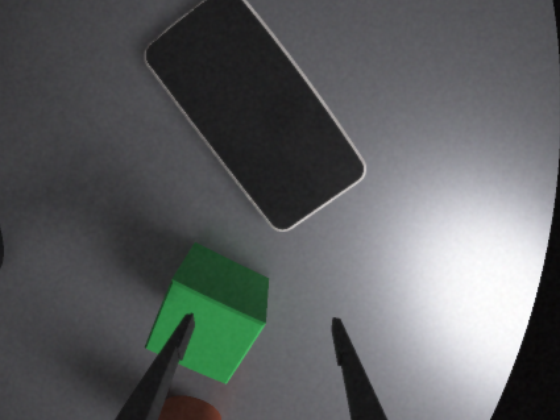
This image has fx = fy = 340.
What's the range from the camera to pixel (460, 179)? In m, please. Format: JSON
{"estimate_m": 0.202}

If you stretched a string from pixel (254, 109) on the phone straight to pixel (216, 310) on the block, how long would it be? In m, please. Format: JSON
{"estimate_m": 0.112}

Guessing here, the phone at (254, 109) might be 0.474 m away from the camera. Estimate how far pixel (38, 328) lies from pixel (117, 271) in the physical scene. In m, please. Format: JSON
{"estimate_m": 0.125}

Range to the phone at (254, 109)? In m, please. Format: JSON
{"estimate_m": 0.184}

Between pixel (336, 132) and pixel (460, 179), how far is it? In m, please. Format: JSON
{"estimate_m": 0.093}

